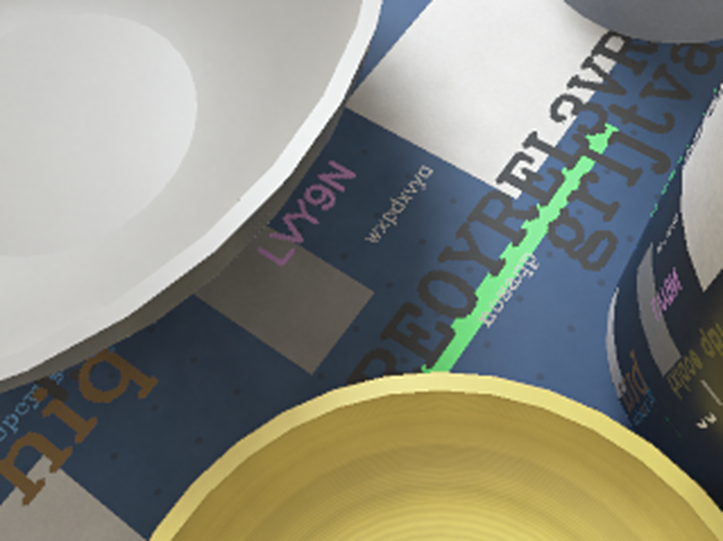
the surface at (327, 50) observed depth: 14.2 cm
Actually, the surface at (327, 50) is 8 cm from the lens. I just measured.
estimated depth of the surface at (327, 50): 8 cm
